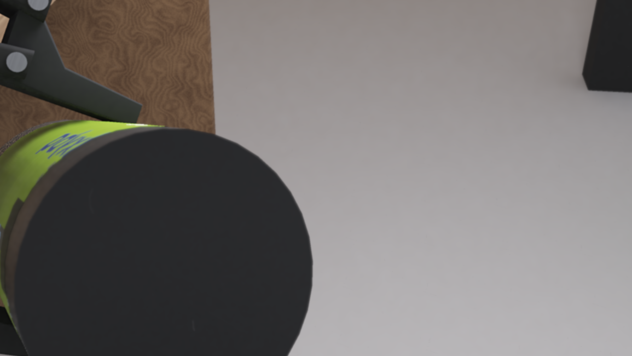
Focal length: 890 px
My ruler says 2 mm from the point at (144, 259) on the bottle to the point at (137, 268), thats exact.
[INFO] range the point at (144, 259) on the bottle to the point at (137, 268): 2 mm
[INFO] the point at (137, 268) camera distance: 164 mm
